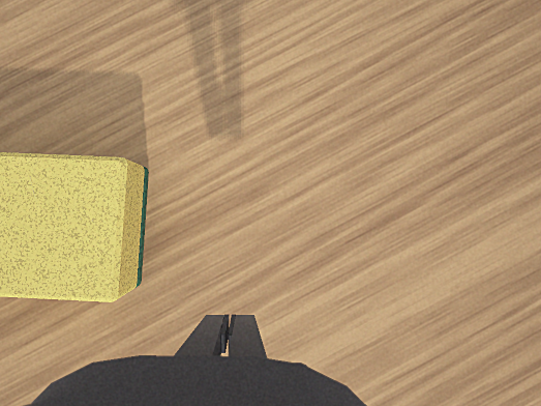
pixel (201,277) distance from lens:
174 mm
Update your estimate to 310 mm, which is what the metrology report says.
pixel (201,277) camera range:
310 mm
